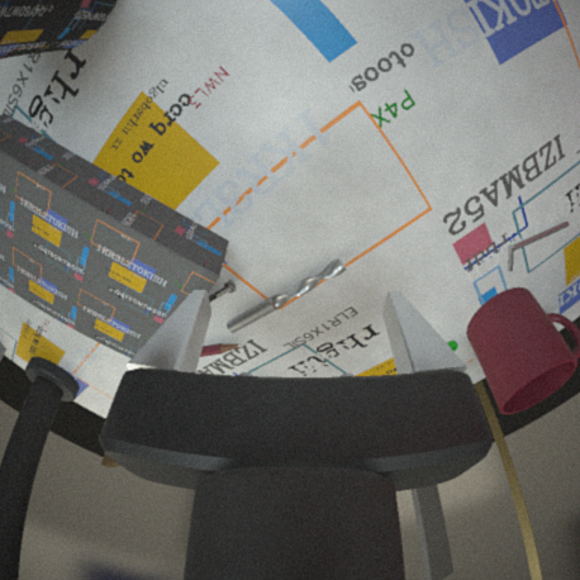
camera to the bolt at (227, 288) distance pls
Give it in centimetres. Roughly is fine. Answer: about 22cm
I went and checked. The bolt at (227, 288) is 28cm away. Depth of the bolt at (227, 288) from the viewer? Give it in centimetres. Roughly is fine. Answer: 28cm
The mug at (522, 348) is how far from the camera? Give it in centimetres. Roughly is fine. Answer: about 25cm
